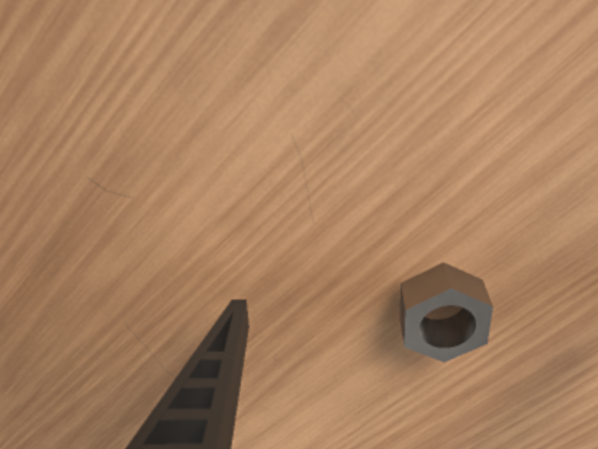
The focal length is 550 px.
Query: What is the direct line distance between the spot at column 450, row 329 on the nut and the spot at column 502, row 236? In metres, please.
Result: 0.026 metres.
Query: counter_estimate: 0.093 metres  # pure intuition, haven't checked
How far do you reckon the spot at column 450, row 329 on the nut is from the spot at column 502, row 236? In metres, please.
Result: 0.026 metres.
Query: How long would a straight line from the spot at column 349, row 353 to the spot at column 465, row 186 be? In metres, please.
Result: 0.054 metres.
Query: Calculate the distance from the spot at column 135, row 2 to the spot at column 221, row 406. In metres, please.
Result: 0.07 metres.
